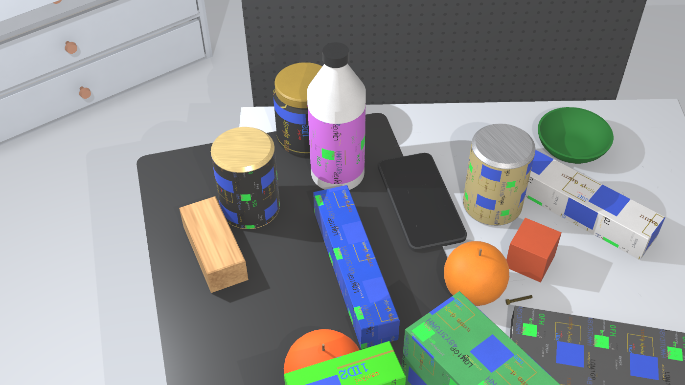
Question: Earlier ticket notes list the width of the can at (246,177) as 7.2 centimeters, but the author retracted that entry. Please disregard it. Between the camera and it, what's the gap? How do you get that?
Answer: True span ~ 7.1 cm
Edges: (215, 182), (276, 173)
Apparent span = sqrt((276 - 215)**2 + (182 - 173)**2) = 62 px
Focal length ~ 850 px
Distance from the camera = focal length * true span / apparent span = 850 * 7.1 / 62 = 97.3 cm
